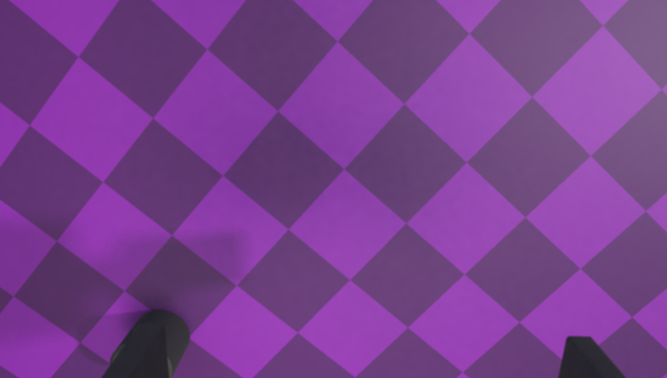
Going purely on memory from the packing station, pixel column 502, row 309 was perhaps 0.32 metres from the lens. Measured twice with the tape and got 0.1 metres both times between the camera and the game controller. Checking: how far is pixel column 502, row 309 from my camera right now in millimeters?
243 mm
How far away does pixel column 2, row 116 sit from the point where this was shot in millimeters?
218 mm
